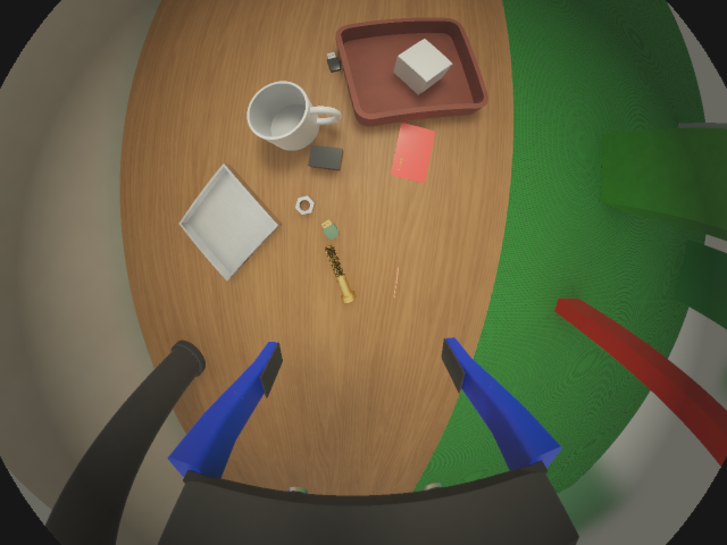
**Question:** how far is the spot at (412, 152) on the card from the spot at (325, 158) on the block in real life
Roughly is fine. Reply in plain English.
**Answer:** Roughly 0.13 meters in a straight line.

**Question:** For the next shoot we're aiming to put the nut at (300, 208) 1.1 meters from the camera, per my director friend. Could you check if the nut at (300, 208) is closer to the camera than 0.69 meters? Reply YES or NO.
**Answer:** YES

